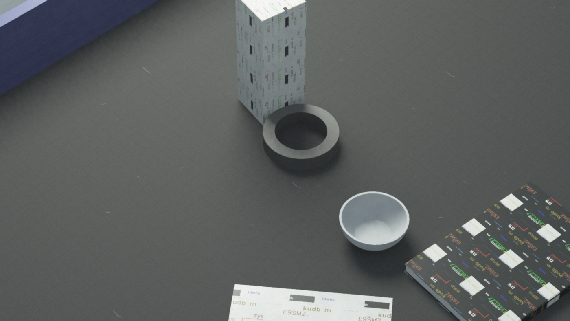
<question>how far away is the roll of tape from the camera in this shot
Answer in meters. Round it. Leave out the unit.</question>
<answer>2.1</answer>
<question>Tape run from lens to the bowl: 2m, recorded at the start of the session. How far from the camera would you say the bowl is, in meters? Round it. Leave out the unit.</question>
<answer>2</answer>
